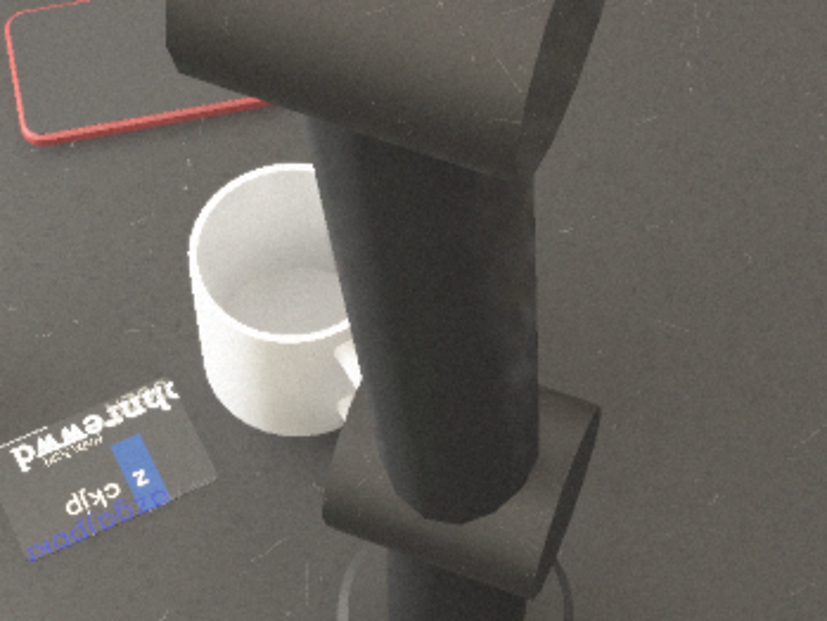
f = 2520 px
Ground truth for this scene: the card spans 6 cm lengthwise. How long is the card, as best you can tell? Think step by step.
Real size = 6.0 cm (given)
Answer: 6.0 cm
